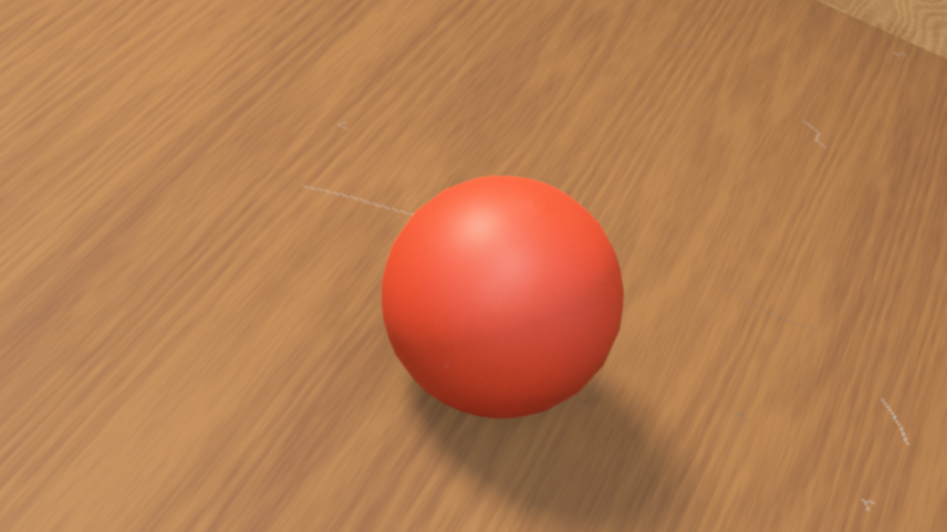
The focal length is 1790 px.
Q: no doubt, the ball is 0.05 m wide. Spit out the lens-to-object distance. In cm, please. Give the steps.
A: Actual size ≈ 5.0 cm (your figure)
Opposite edges: (416, 211), (587, 382)
Apparent size = √((587 − 416)² + (382 − 211)²) = 242 px
Depth = focal length × actual size / apparent size = 1790 × 5.0 / 242 = 37.0 cm
